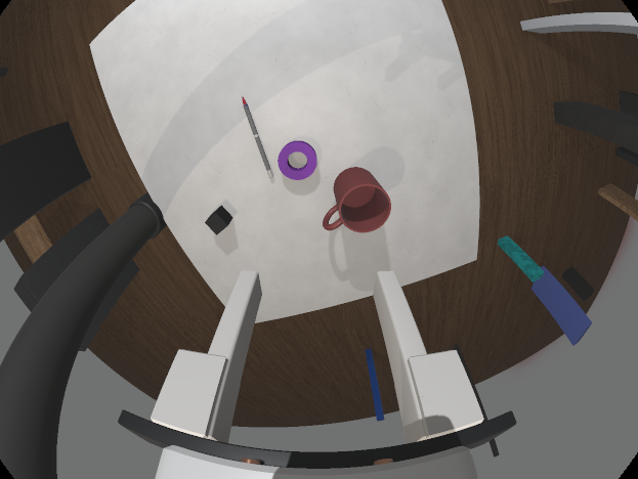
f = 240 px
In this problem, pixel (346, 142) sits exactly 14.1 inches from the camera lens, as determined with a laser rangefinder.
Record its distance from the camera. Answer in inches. 14.1 inches
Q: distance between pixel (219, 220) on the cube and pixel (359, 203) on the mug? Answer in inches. 9.6 inches
